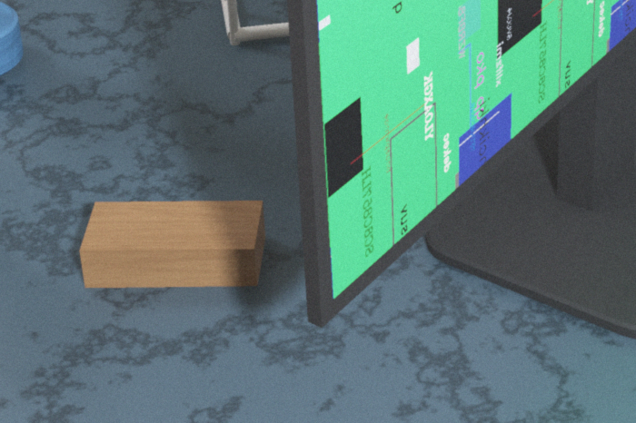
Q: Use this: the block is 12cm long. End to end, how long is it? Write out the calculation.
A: Actual size: about 12.0 cm (your figure)
There's nothing to calculate: the length is 12.0 cm.
